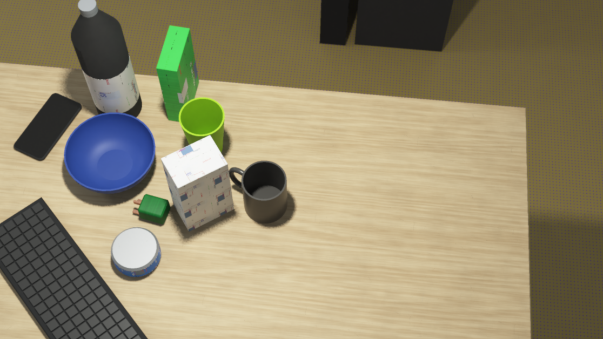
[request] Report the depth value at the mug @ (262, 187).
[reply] 1.69 meters
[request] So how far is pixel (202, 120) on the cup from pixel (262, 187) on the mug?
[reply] 0.17 meters
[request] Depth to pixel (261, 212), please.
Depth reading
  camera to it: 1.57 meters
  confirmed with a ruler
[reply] 1.57 meters
